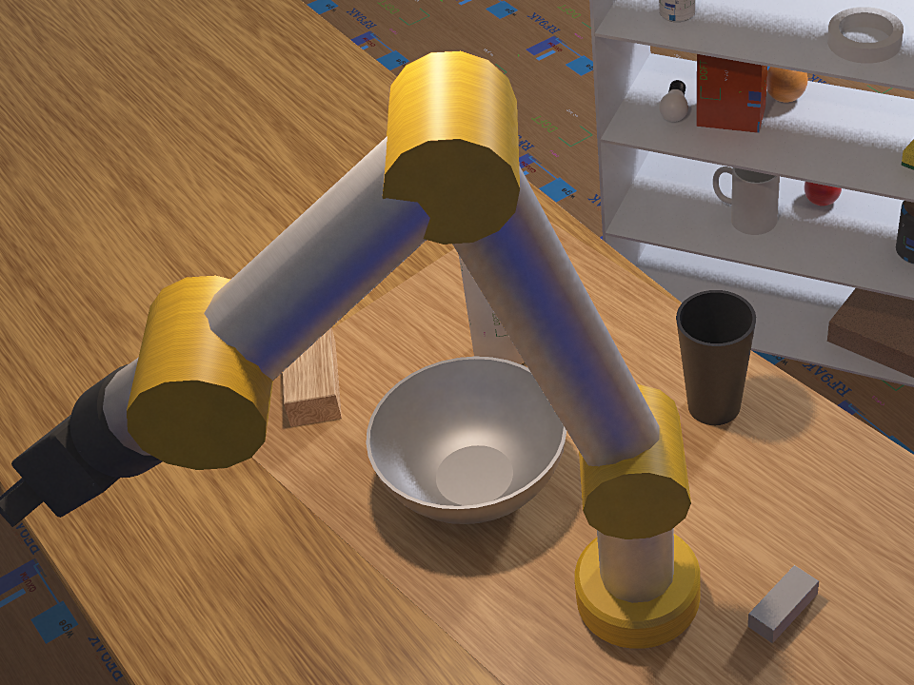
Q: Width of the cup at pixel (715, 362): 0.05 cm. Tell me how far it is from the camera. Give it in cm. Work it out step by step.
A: 0.05 cm can't be right, so I'll go by the picture.
True size ≈ 5.4 cm
Edge pixels: (682, 357), (748, 357)
Size in pixels = 748 − 682 = 66 px
Focal length ≈ 1440 px
Depth = focal length × true size / size in pixels = 1440 × 5.4 / 66 = 117.8 cm
